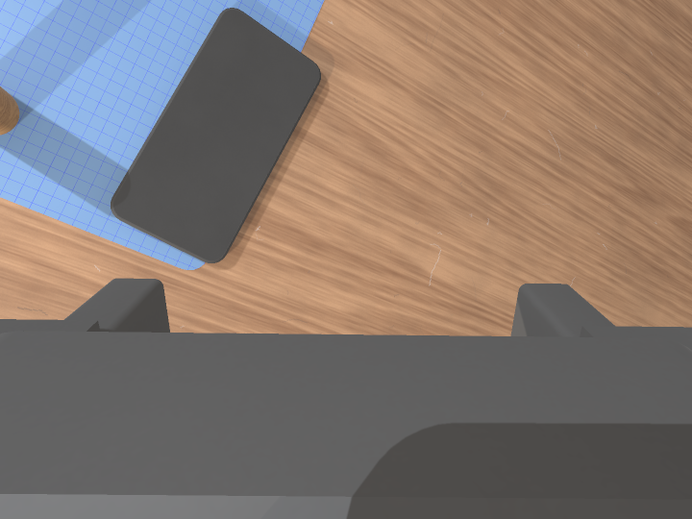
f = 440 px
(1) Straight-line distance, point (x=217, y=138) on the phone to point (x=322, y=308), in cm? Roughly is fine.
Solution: Approximately 14cm.
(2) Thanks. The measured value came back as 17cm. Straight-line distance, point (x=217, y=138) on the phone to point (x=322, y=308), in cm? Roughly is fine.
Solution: Straight line: 17cm.
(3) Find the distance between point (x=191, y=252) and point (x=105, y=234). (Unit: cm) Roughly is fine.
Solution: I get 6cm.
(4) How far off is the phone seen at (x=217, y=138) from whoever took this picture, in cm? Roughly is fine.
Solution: Depth: 36cm.
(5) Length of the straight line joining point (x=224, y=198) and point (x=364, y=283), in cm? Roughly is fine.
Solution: Straight line: 15cm.
